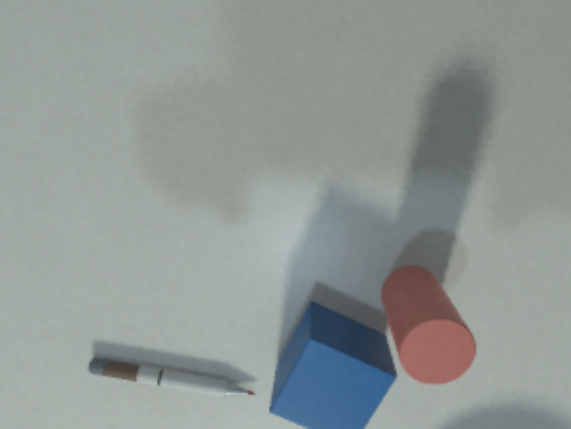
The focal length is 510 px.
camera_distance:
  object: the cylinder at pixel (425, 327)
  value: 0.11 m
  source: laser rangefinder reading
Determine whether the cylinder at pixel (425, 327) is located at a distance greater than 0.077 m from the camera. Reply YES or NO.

YES.

